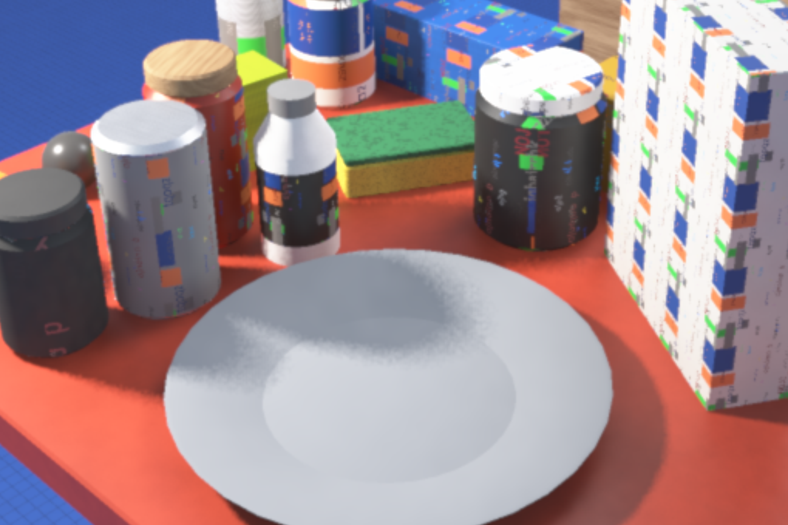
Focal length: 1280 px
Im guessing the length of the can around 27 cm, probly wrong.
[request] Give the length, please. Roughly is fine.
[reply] 13 cm.
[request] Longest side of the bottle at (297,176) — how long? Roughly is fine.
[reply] 12 cm.
